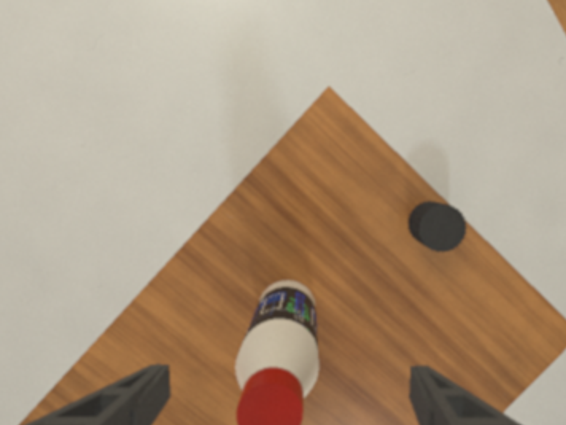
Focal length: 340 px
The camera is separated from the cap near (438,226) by 23 cm.
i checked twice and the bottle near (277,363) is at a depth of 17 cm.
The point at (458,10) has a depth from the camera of 24 cm.
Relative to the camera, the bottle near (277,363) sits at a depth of 17 cm.
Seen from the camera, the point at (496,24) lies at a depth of 24 cm.
